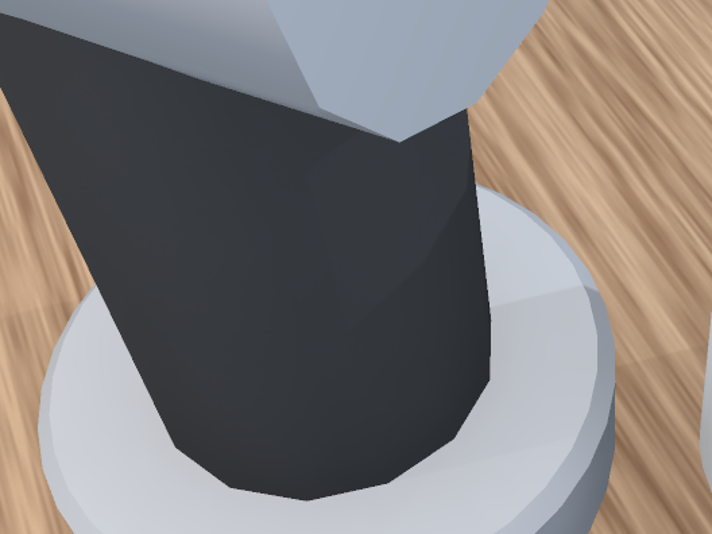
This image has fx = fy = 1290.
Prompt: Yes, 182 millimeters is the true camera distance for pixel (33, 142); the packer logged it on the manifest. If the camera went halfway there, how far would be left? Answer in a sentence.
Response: That comes to 91 millimeters.

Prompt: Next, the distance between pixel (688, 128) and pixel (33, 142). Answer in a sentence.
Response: A straight line from pixel (688, 128) to pixel (33, 142) would be 184 millimeters long.

